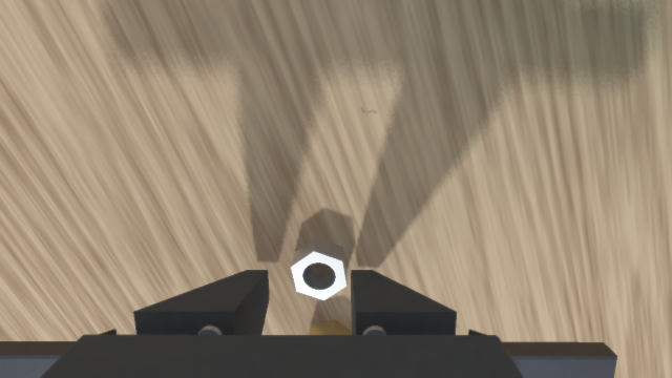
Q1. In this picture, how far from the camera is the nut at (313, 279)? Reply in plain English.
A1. 141 millimetres or so.

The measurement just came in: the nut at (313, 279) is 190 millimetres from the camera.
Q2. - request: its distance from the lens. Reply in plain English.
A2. The stated value is 190 millimetres.

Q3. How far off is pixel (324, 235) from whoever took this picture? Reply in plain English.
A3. That's 187 millimetres.

